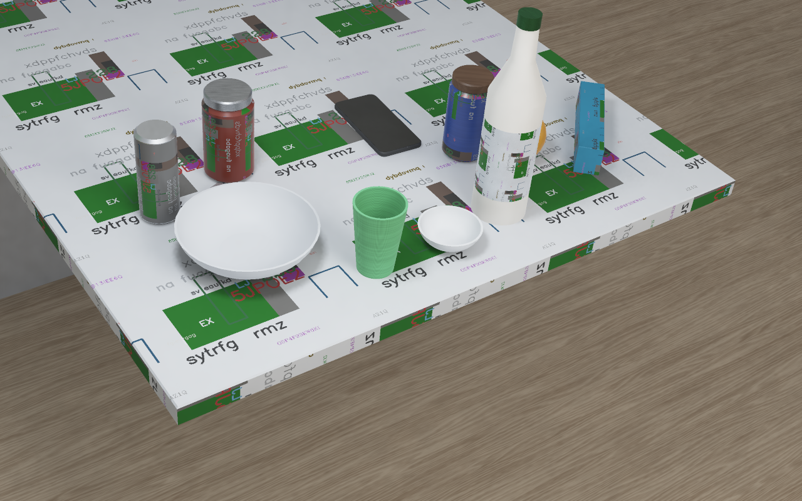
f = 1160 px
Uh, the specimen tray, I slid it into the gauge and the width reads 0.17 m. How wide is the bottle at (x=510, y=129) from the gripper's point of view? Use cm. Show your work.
Distance ≈ 149.3 cm
Opposite edges: (484, 111), (542, 120)
Size in the image = √((542 − 484)² + (120 − 111)²) = 59 px
True size = distance × size in the image / focal length = 149.3 × 59 / 1160 = 7.6 cm
